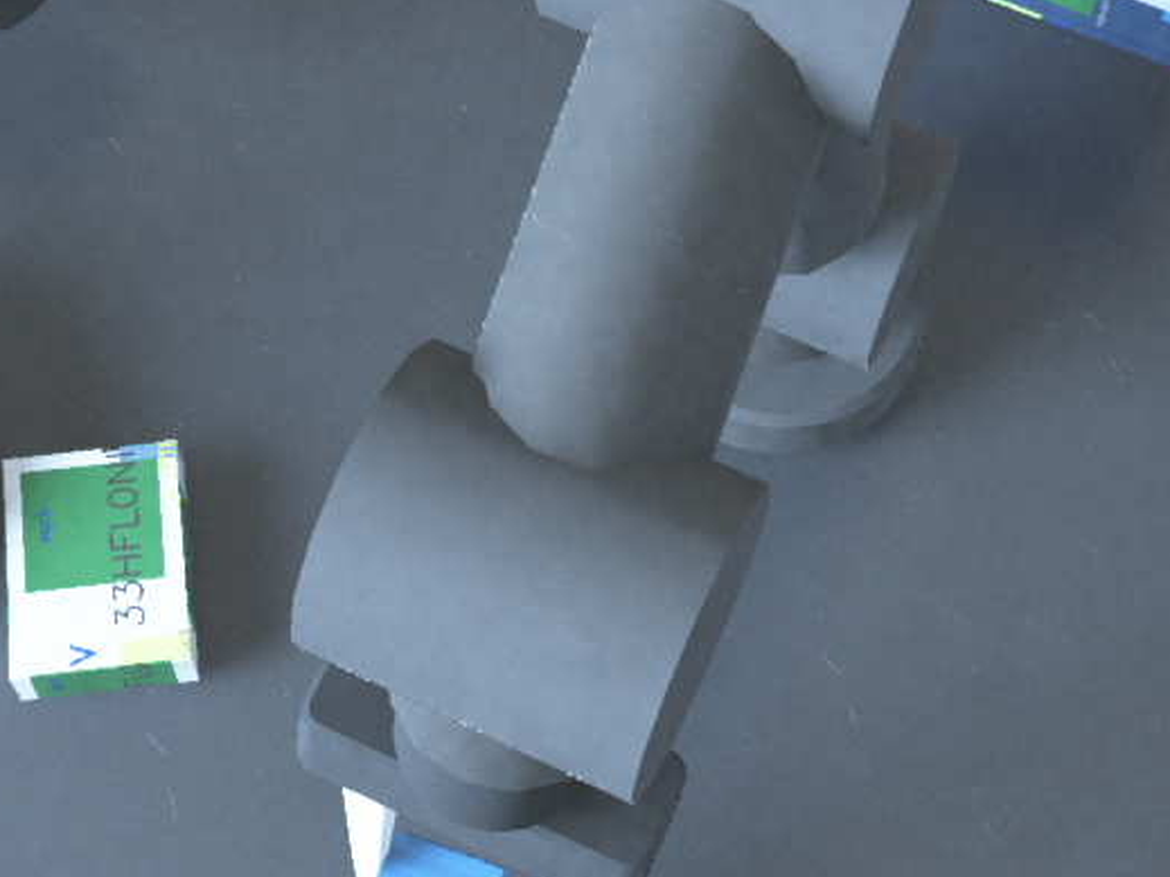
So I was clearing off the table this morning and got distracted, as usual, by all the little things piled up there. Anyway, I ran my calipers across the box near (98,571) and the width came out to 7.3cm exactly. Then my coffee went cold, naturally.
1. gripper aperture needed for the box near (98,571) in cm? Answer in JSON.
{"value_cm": 7.3}
